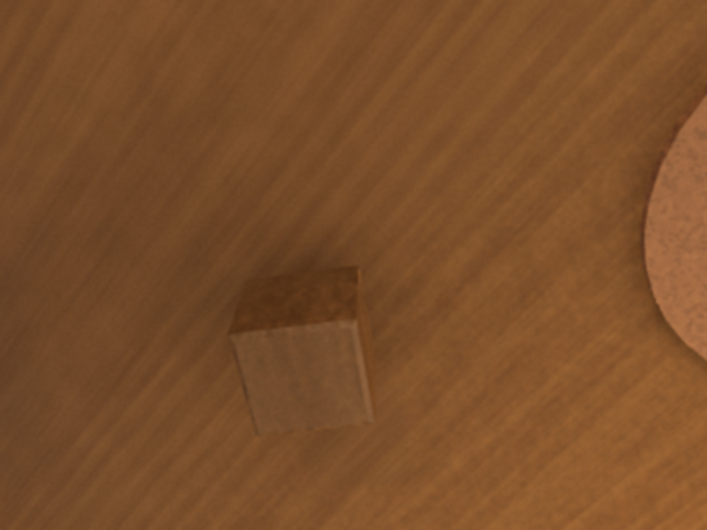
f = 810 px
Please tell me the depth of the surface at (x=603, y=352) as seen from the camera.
about 8.5 inches
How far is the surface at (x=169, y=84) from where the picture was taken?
about 7.4 inches
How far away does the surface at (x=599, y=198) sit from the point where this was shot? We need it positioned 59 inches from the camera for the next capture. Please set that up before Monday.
about 7.7 inches
